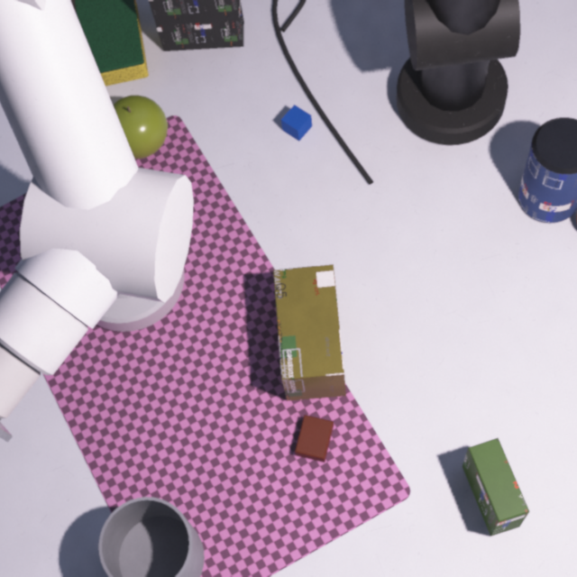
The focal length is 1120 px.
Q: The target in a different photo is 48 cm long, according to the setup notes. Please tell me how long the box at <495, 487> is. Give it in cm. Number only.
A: 8.9
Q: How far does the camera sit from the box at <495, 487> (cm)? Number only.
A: 105.3
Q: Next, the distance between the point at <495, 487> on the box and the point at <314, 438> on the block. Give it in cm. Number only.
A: 19.4
